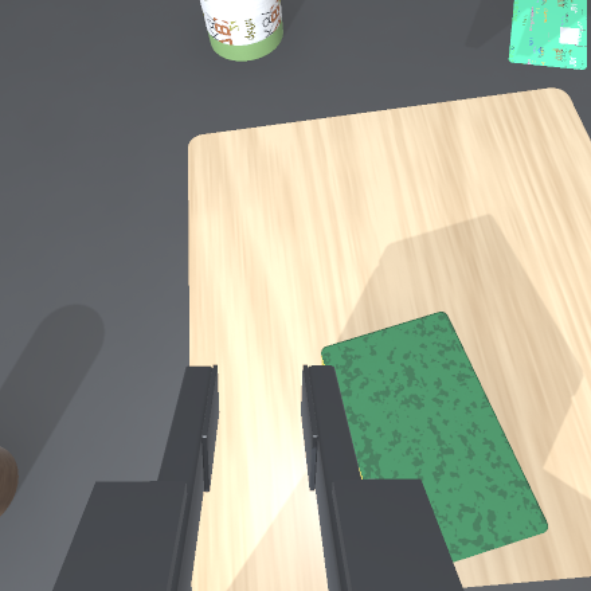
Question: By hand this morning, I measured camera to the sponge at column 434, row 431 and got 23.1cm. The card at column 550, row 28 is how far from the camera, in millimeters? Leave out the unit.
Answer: 379

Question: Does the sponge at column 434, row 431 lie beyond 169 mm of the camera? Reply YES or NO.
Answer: YES.

